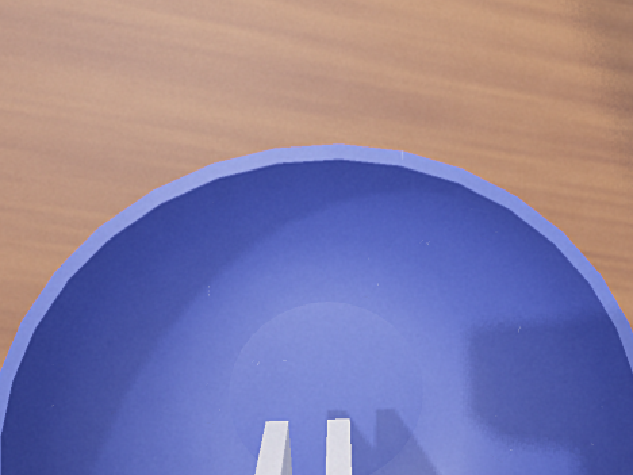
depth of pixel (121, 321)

142 mm

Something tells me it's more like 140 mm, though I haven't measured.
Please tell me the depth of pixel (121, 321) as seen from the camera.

142 mm

